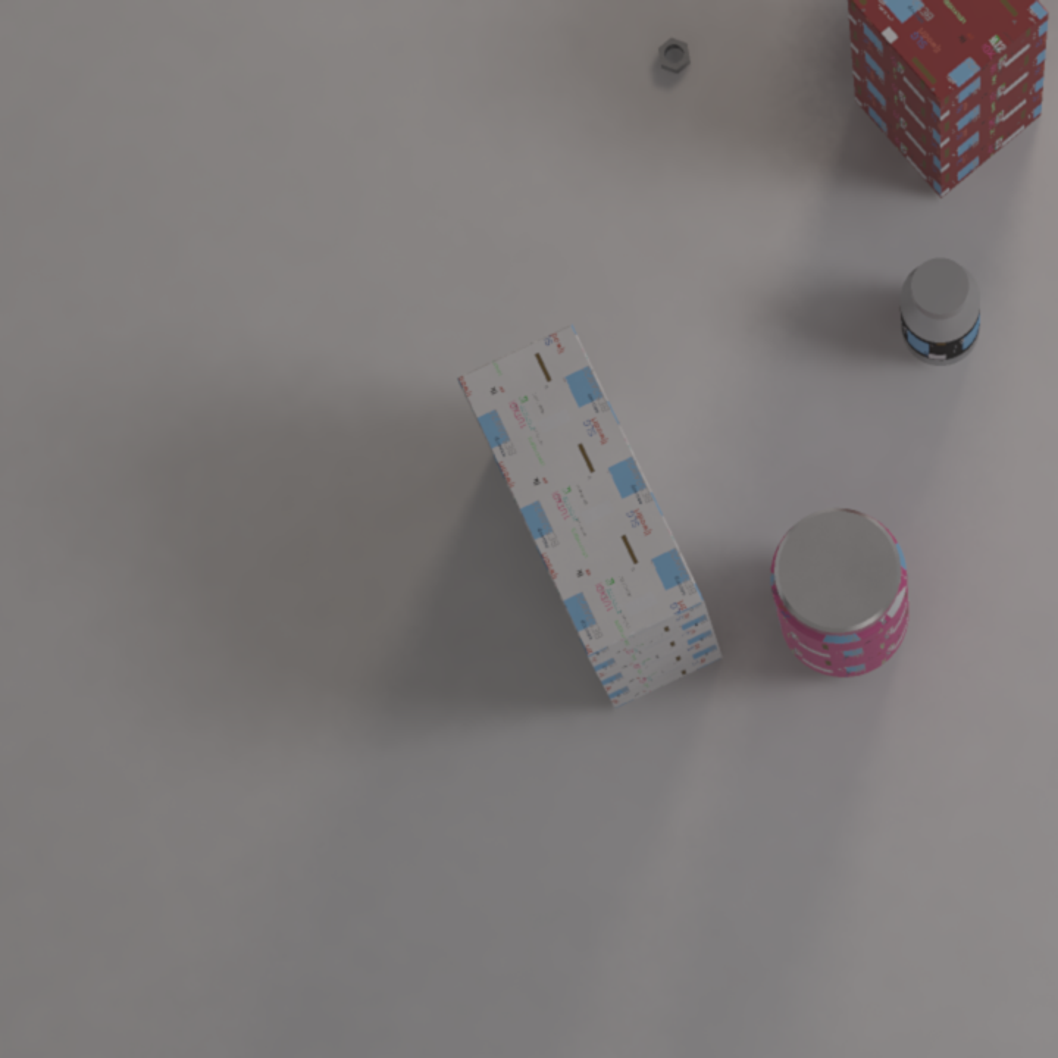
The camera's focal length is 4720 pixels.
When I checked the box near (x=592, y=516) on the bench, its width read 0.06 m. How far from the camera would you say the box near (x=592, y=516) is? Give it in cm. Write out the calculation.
Actual size ≈ 6.0 cm (your figure)
Edge pixels: (536, 543), (650, 489)
Size in pixels = sqrt((650 - 536)^2 + (543 - 489)^2) = 126 px
Distance = focal length * actual size / size in pixels = 4720 * 6.0 / 126 = 224.8 cm
